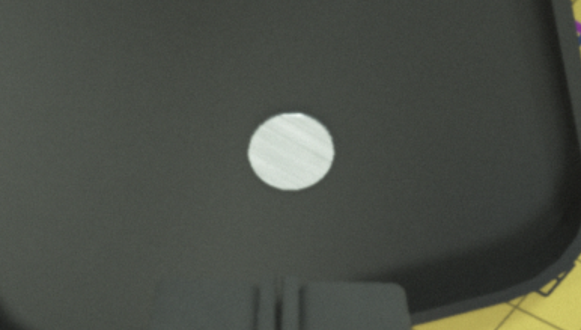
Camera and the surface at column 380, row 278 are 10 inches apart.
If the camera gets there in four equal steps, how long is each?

2.5 inches

